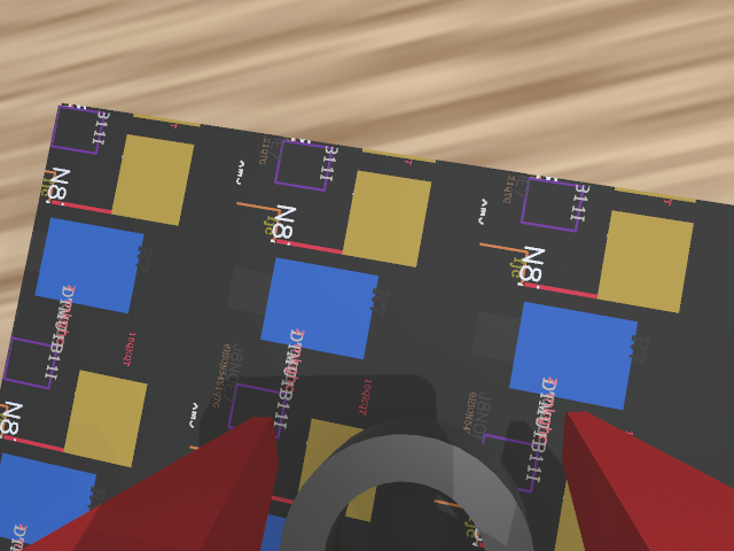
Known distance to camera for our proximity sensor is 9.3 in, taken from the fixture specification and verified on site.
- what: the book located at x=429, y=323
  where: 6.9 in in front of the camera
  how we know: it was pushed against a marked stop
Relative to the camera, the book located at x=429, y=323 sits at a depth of 6.9 in.
